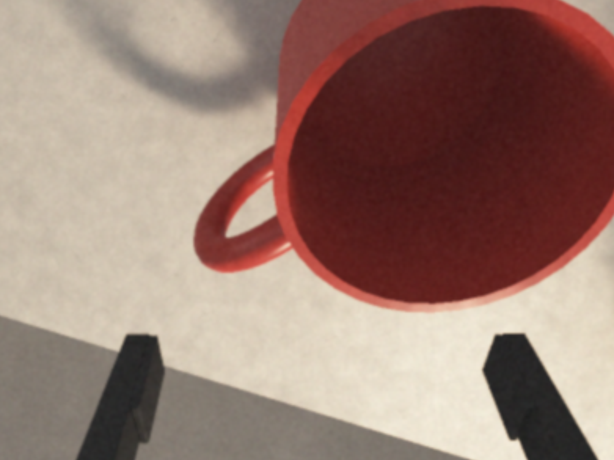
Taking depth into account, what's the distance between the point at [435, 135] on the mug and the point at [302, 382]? 149 millimetres
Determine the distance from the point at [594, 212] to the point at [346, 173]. 80 millimetres
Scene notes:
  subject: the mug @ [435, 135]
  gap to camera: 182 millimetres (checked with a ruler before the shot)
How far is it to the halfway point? 91 millimetres
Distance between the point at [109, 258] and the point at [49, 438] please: 243 millimetres
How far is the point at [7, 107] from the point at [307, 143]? 110 millimetres
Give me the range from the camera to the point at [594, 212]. 116 millimetres
